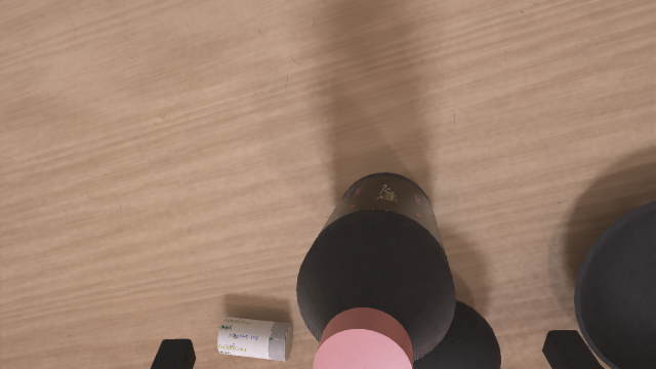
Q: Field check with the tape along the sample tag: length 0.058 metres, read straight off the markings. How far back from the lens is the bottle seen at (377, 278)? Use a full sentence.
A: Along the camera's viewing axis, the bottle seen at (377, 278) is 0.145 metres out.
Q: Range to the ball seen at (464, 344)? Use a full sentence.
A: The camera is separated from the ball seen at (464, 344) by 0.231 metres.
